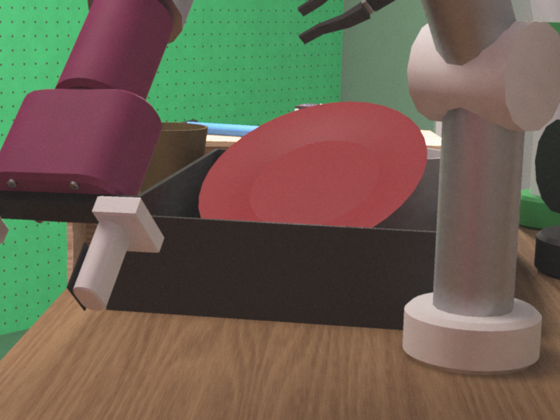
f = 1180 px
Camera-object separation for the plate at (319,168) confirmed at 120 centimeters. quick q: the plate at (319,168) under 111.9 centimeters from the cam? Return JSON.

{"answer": false}

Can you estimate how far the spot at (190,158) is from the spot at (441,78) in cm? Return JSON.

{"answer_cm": 59.2}

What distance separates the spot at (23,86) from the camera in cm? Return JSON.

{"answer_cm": 441.6}

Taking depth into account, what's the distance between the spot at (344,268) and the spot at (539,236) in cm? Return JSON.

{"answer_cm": 30.4}

